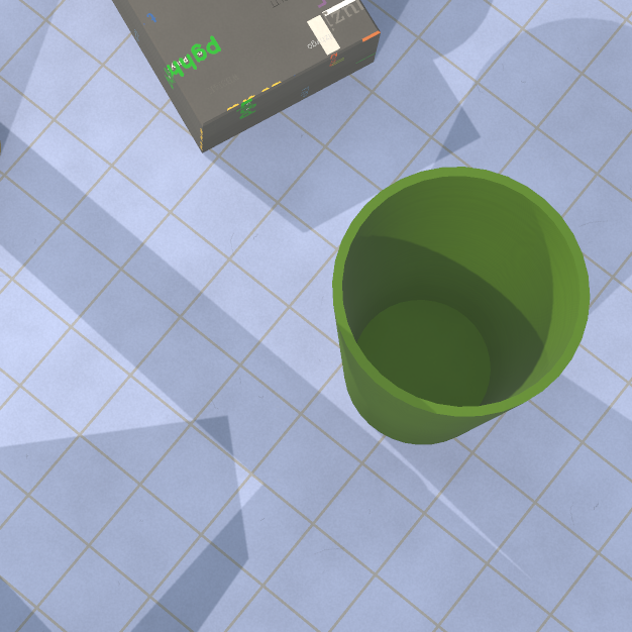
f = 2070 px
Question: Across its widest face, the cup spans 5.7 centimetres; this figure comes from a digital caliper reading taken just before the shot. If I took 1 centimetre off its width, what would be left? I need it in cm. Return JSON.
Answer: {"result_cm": 4.7}

